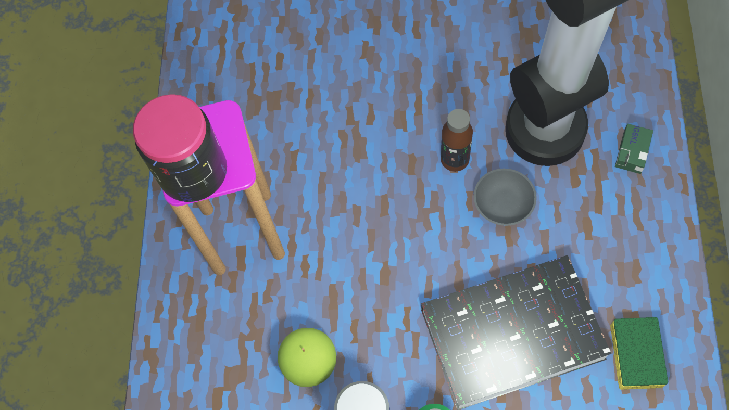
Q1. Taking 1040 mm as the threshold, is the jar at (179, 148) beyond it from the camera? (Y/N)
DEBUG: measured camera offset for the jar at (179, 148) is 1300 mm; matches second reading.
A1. Y

